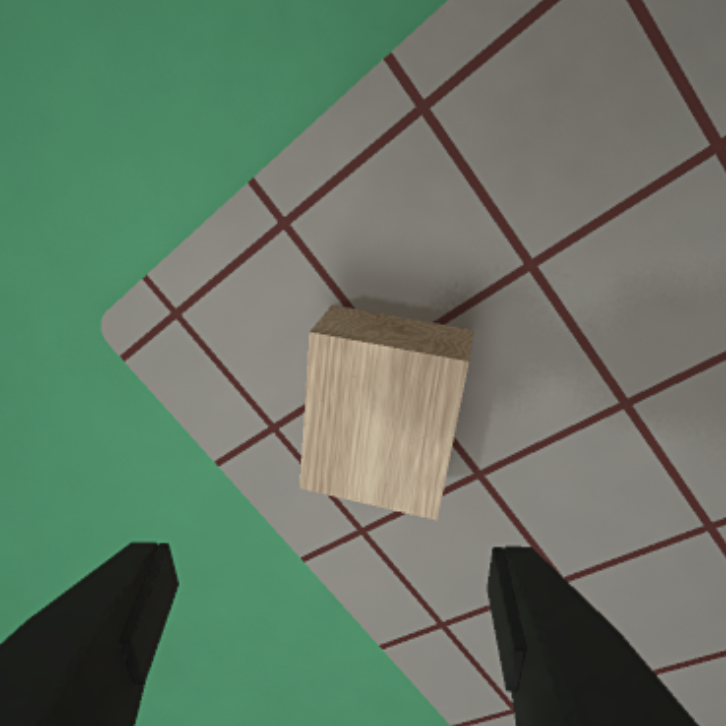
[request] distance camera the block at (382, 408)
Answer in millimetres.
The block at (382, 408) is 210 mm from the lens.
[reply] 210 mm
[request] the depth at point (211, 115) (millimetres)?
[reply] 210 mm
